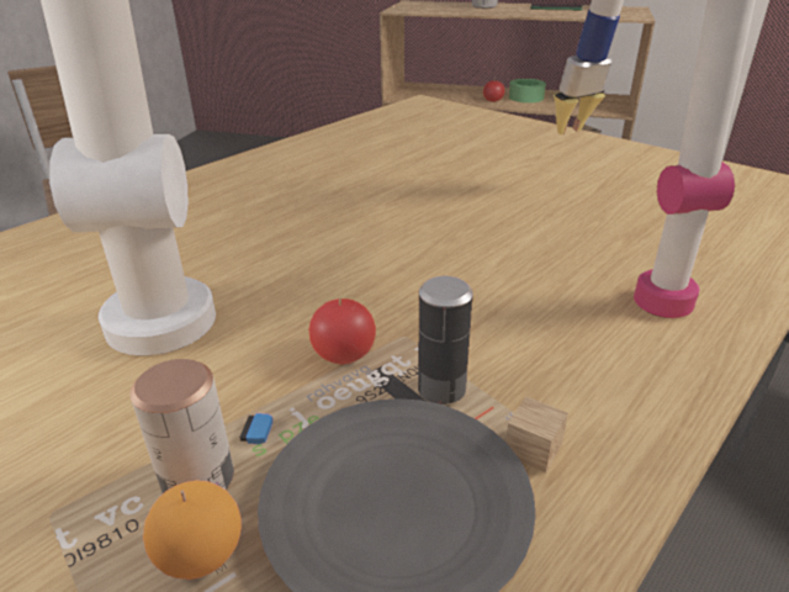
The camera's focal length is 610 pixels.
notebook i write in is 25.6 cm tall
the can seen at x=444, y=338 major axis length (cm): 13.7
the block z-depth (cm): 55.8
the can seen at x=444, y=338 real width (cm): 5
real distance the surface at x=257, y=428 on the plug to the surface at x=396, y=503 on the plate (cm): 16.5
